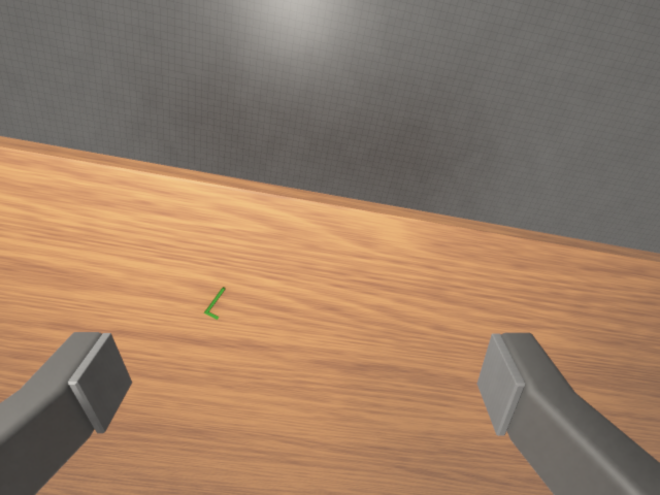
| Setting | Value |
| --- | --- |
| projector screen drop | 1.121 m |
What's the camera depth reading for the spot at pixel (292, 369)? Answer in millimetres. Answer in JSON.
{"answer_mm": 519}
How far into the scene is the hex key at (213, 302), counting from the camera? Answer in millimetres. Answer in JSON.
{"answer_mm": 453}
